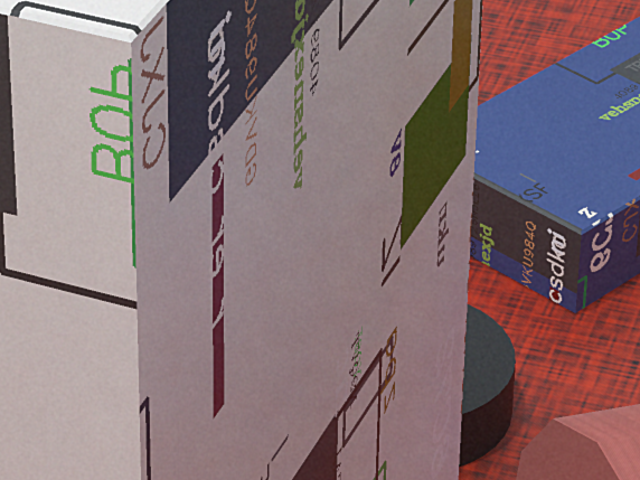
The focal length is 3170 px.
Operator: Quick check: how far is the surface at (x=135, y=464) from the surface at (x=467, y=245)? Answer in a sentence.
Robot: The distance is about 19.1 cm.
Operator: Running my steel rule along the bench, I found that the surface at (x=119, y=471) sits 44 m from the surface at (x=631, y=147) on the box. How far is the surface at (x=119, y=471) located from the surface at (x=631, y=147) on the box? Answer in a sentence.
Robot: Roughly 44 cm. The 44 m figure must have the wrong number or unit.
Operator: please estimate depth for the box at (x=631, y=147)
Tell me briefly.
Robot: 98.3 cm.
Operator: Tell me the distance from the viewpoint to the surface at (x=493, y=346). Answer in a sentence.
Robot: That's 91.5 cm.
